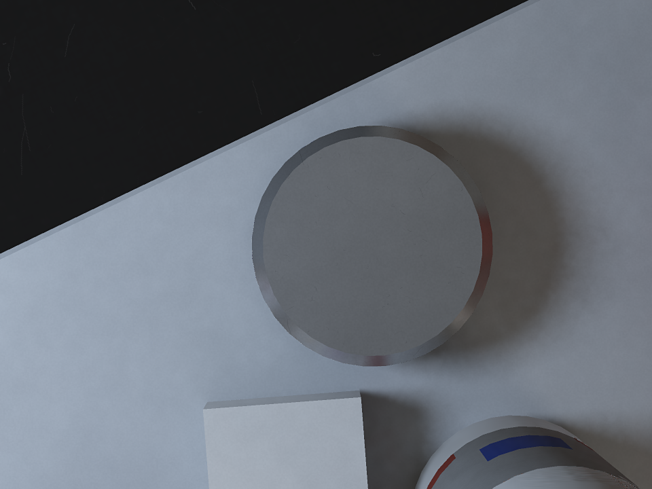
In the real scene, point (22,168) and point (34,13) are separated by 0.131 m, point to point.
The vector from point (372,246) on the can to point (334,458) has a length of 0.077 m.
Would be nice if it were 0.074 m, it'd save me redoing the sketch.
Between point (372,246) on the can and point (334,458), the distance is 0.077 m.
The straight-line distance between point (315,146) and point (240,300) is 0.07 m.
